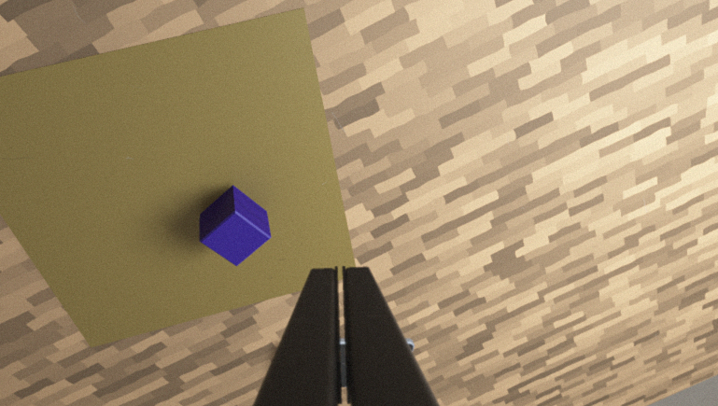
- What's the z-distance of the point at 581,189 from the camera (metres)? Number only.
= 0.54
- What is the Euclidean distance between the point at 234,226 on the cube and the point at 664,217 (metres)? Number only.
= 0.46
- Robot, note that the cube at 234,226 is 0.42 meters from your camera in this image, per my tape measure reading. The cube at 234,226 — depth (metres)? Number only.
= 0.42
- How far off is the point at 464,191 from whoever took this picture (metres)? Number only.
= 0.51
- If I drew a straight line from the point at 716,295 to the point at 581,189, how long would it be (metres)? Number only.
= 0.31
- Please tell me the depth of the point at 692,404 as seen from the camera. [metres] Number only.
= 2.19
